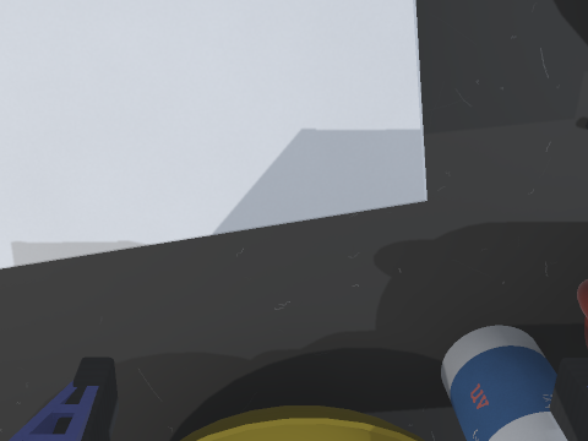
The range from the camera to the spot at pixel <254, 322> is 11.5in.
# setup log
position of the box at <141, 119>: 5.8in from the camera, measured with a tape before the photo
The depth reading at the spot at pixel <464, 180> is 10.5in.
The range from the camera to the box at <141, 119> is 5.8in.
